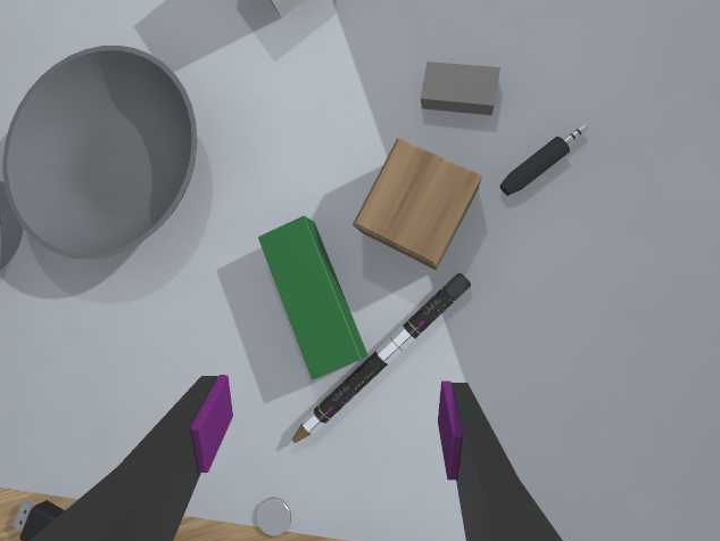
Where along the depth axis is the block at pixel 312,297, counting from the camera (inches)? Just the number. 8.5
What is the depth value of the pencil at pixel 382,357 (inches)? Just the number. 8.5
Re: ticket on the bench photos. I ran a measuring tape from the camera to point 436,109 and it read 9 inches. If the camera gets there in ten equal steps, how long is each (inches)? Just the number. 0.9
